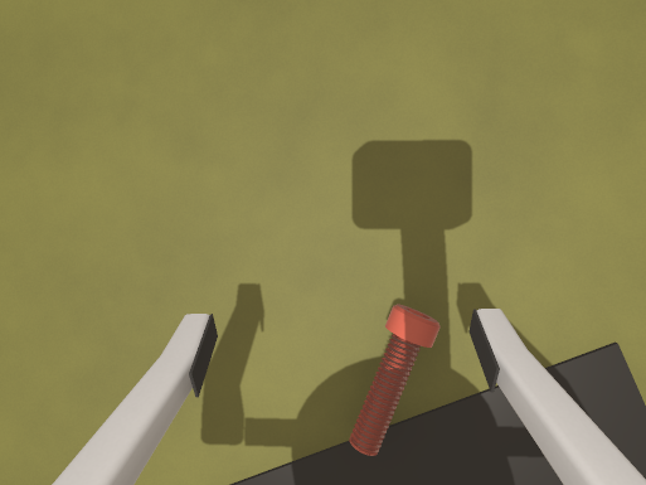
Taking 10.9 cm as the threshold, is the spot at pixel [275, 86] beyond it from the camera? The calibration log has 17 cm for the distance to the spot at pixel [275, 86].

Yes.

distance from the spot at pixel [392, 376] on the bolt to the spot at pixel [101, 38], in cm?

Roughly 17.7 cm.

